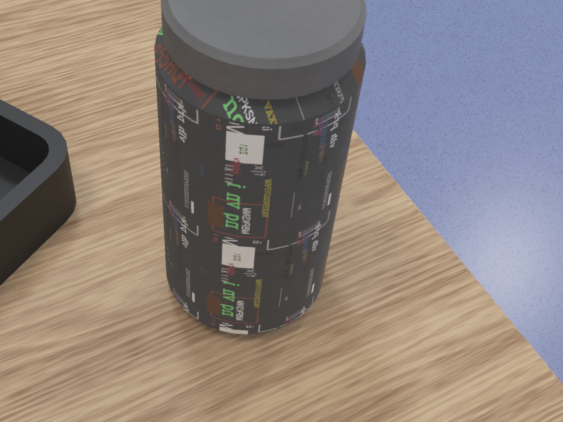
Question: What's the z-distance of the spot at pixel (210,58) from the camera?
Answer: Roughly 225 millimeters.

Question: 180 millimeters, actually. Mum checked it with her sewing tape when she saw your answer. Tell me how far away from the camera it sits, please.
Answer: 180 millimeters.

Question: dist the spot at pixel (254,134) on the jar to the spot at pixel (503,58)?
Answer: Roughly 1031 millimeters.

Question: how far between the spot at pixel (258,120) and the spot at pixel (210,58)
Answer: Roughly 18 millimeters.

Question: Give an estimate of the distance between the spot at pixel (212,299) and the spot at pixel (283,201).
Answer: Roughly 50 millimeters.

